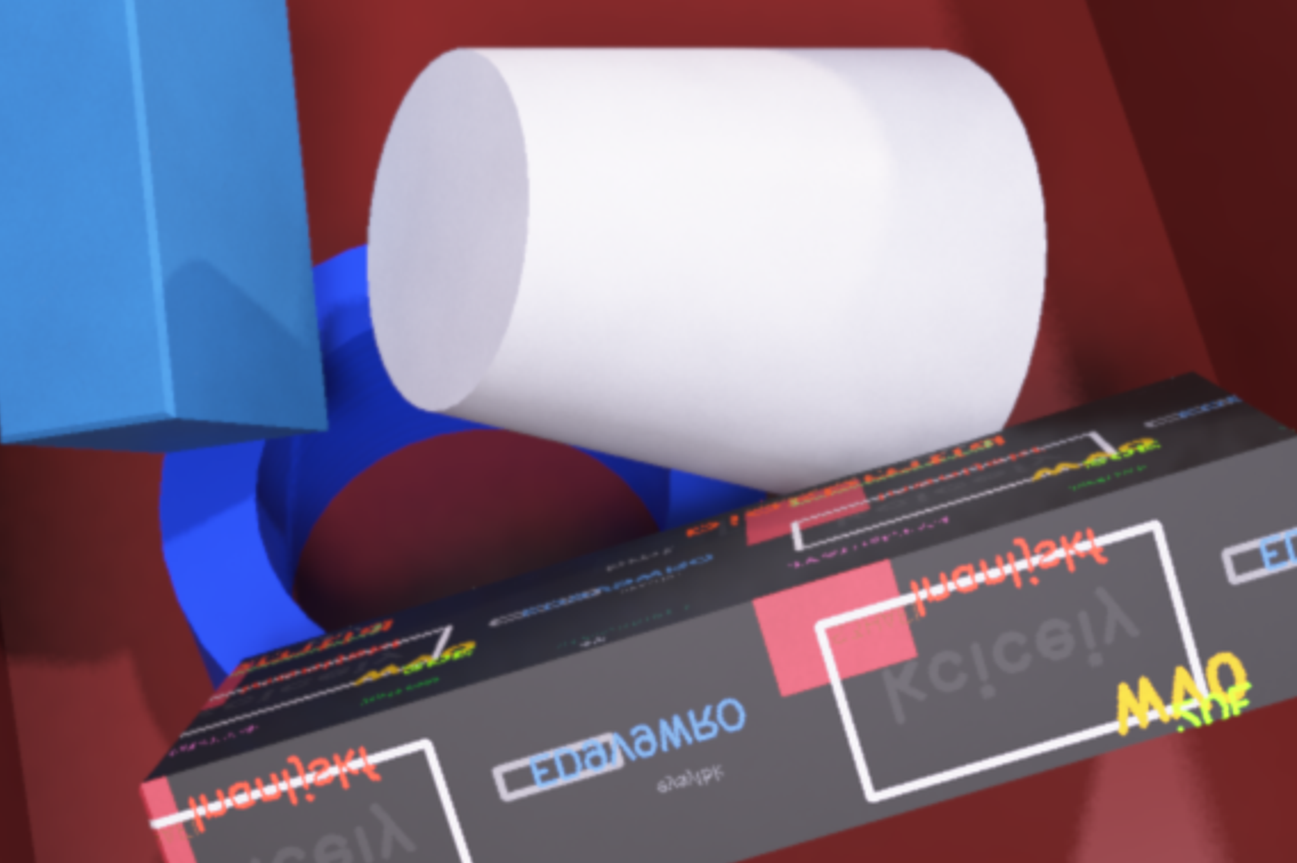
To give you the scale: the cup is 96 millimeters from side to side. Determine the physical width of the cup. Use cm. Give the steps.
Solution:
Physical size ≈ 9.6 cm (your figure)
No estimate is needed, so the answer is 9.6 cm.
